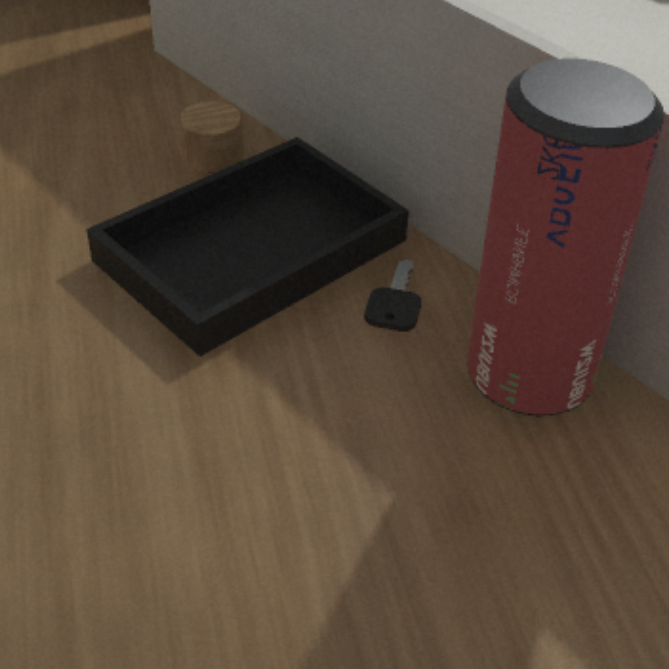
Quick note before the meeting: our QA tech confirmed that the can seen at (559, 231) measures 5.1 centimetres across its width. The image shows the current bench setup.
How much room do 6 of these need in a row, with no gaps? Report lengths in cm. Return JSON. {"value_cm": 30.6}
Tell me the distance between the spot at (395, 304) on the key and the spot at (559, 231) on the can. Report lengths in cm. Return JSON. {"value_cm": 12.1}
